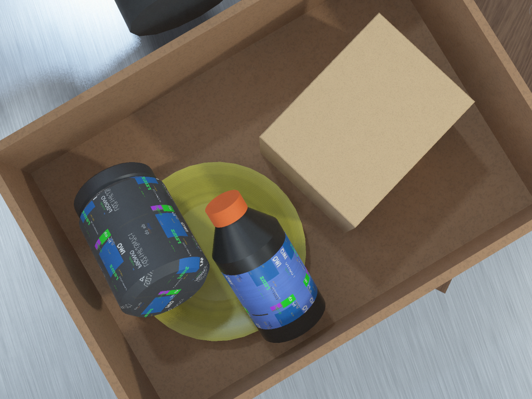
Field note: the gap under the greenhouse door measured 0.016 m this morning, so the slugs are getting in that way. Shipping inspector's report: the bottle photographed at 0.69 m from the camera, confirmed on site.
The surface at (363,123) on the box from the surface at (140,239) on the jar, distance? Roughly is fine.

0.19 m.

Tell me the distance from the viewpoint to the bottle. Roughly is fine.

0.69 m.

